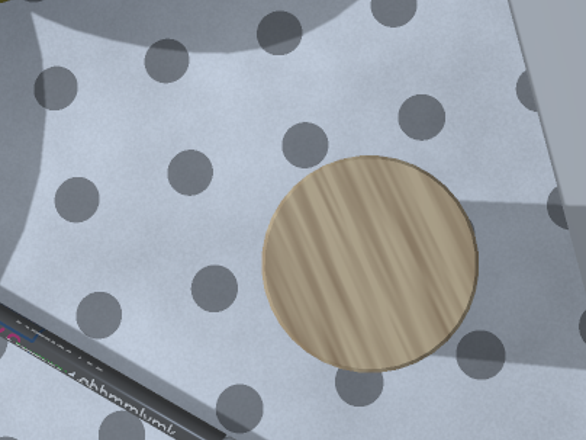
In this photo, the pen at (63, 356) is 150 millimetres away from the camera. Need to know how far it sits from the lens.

Using the given value, 150 millimetres.

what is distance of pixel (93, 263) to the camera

157 millimetres.

